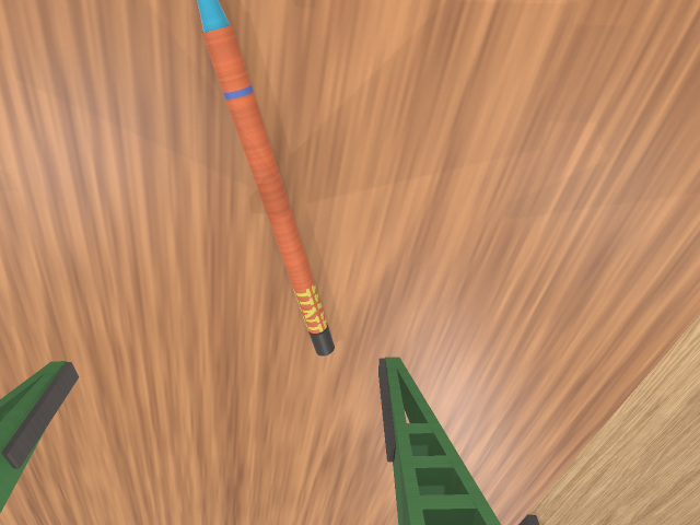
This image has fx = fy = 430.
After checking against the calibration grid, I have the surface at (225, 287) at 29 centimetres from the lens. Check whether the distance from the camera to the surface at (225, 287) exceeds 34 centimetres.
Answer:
no
